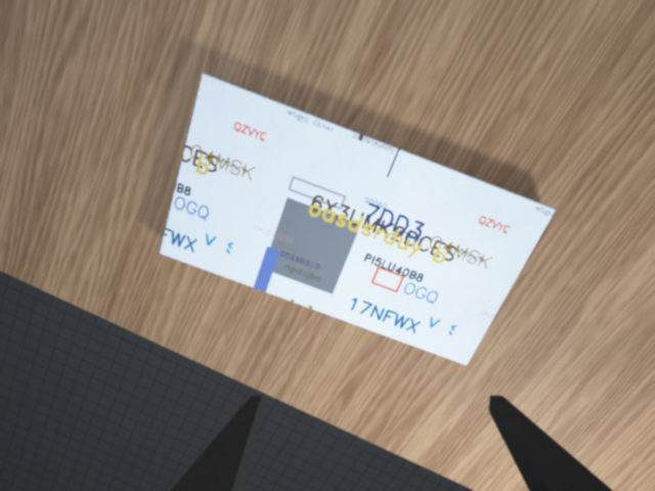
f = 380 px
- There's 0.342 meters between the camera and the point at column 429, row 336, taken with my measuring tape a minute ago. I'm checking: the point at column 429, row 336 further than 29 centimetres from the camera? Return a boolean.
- true
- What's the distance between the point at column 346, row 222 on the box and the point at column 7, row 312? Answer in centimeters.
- 160.6 centimetres
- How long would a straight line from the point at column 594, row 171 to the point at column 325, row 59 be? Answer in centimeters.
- 23.8 centimetres
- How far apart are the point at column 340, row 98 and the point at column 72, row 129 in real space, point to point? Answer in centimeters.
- 23.7 centimetres
